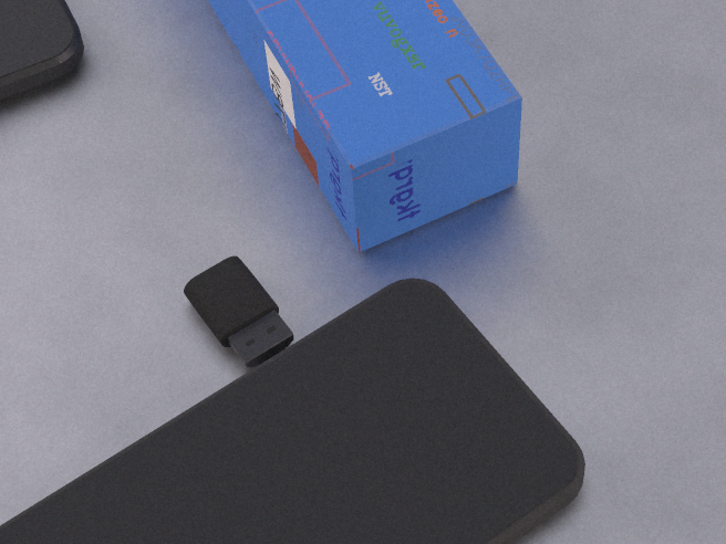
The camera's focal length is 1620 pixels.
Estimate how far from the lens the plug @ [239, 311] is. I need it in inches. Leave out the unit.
16
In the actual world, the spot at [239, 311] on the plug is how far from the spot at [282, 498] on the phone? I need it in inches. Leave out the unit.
2
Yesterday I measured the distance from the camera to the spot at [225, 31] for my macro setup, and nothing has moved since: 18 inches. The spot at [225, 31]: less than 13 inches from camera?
No.
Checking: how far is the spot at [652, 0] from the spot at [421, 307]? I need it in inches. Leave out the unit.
5
